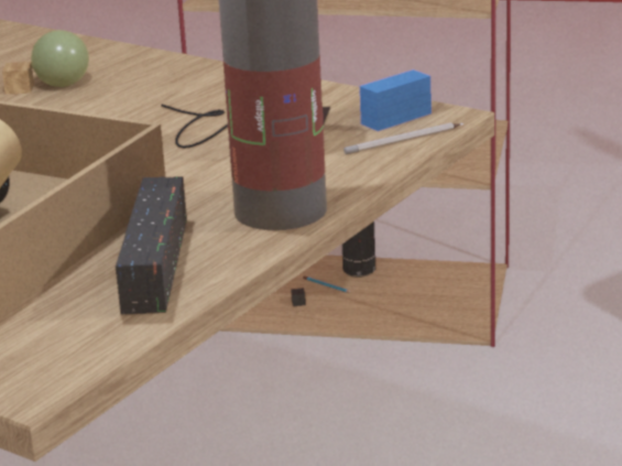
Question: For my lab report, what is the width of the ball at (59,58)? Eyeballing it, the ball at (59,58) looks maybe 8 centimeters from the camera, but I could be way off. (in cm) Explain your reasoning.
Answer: Distance ≈ 165.4 cm
Edge pixels: (31, 58), (88, 58)
Span in pixels = 88 − 31 = 57 px
Focal length ≈ 1420 px
True span = distance × span in pixels / focal length = 165.4 × 57 / 1420 = 6.6 cm
